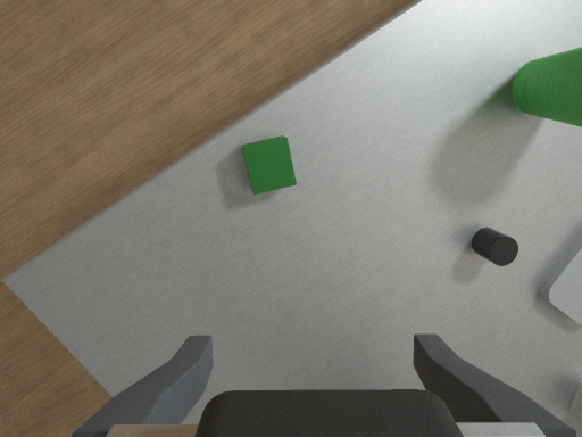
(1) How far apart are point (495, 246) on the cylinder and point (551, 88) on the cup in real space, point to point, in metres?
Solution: 0.138
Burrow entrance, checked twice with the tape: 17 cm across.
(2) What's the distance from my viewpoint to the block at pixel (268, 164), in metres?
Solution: 0.383
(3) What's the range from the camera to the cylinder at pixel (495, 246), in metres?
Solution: 0.428
